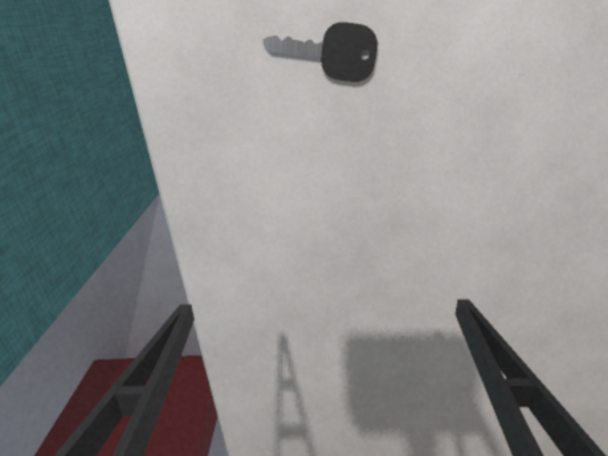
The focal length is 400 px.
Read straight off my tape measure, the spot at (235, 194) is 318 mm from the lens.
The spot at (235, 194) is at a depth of 318 mm.
